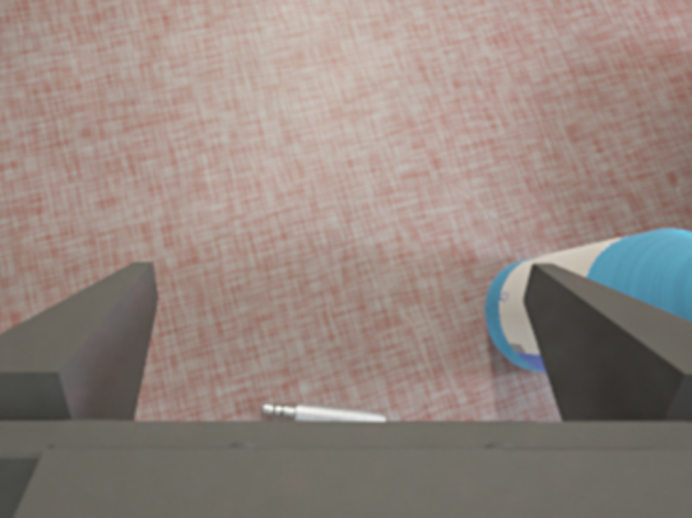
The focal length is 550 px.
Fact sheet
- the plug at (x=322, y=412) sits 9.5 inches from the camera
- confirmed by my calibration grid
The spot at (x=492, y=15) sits 11.4 inches from the camera.
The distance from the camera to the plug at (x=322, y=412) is 9.5 inches.
